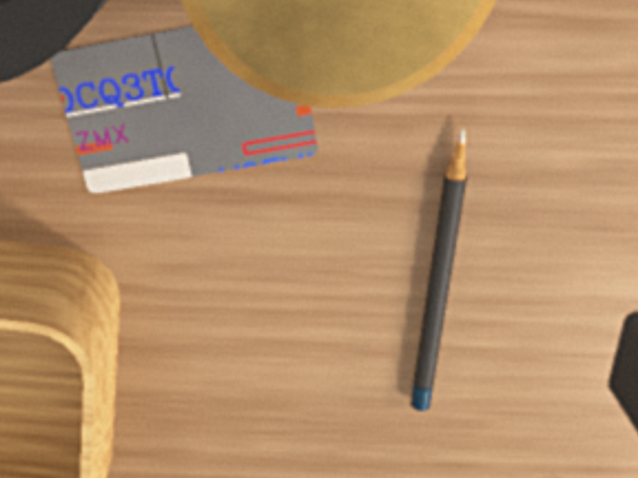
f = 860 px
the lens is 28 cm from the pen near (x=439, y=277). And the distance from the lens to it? 28 cm
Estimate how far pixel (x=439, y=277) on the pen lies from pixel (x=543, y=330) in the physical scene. 5 cm
